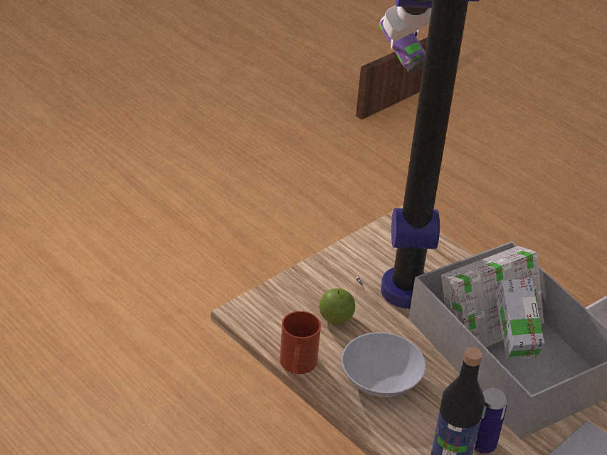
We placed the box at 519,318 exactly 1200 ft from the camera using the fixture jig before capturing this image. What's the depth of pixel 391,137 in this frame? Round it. 15 ft.
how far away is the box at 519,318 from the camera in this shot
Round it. Roughly 7 ft. The 1200 ft figure must have the wrong number or unit.
